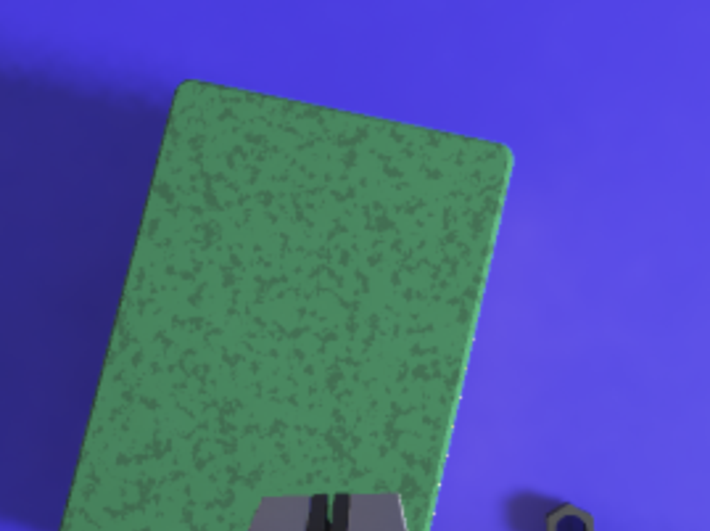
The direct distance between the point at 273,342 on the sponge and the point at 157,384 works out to 2.2 centimeters.
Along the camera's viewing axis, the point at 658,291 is 18.3 centimeters out.
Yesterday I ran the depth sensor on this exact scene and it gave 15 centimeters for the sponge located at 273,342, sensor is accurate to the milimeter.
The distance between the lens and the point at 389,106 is 19.1 centimeters.
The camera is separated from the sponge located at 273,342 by 15 centimeters.
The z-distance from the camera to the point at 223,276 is 15.3 centimeters.
